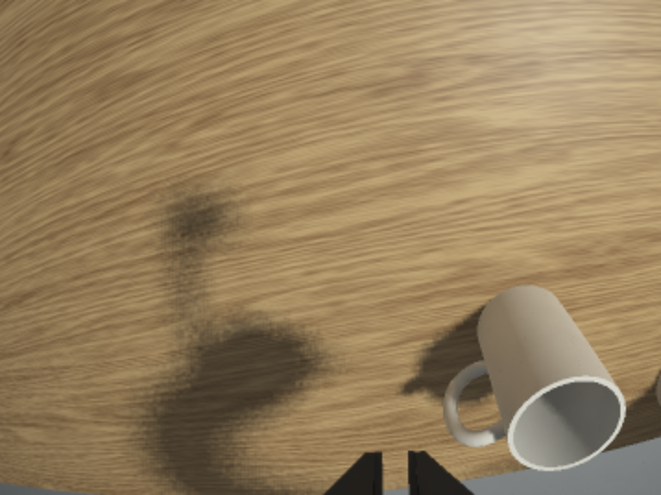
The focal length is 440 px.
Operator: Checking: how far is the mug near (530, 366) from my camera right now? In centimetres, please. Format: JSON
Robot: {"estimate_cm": 20.6}
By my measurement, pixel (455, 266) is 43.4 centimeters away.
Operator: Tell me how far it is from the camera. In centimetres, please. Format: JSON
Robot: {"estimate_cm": 43.4}
